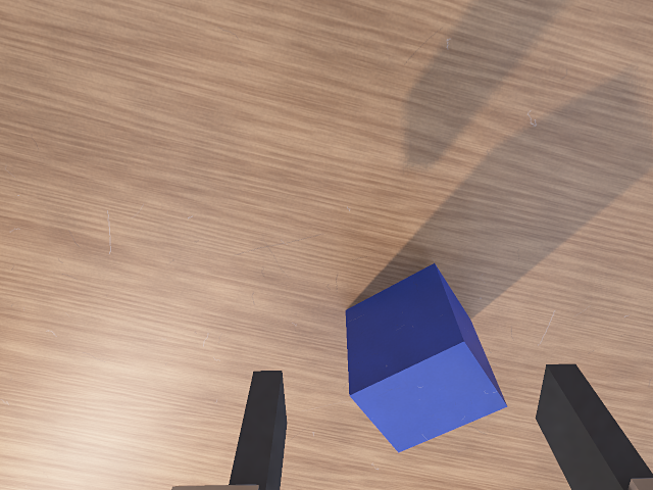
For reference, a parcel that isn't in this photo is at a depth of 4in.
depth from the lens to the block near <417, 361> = 5in
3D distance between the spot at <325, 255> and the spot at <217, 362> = 3in
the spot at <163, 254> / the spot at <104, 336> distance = 2in
